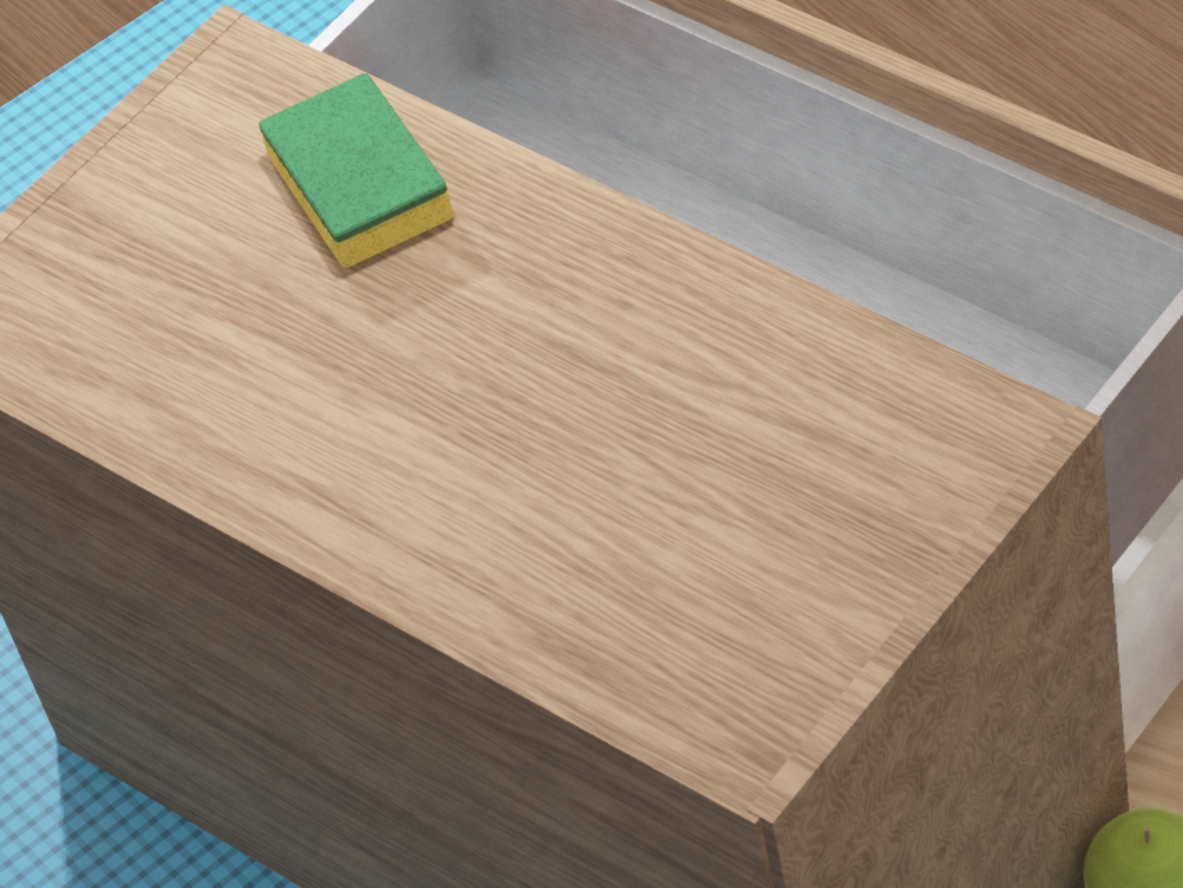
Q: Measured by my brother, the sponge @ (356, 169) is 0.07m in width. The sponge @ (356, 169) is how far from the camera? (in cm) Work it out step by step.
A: Physical span ≈ 7.0 cm (your figure)
Edge pixels: (302, 205), (411, 133)
Apparent span = √((411 − 302)² + (205 − 133)²) = 131 px
Focal length ≈ 3810 px
Depth = focal length × physical span / apparent span = 3810 × 7.0 / 131 = 203.6 cm
